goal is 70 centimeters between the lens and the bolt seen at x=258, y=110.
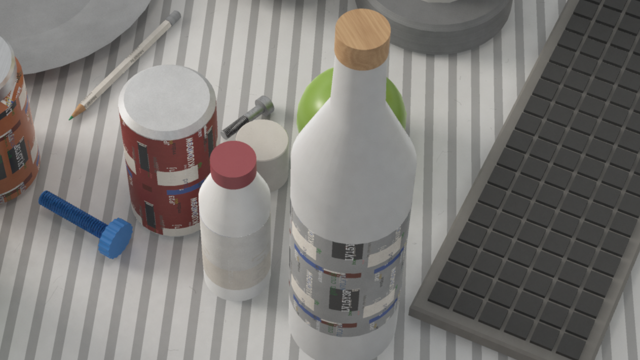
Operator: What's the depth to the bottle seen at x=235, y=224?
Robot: Roughly 97.4 centimeters from the viewpoint.
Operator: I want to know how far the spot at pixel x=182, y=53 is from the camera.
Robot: Its depth is about 118.7 centimeters.
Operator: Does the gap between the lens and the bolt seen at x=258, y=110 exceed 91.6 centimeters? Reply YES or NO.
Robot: YES
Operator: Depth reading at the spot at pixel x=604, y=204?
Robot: Roughly 108.9 centimeters.
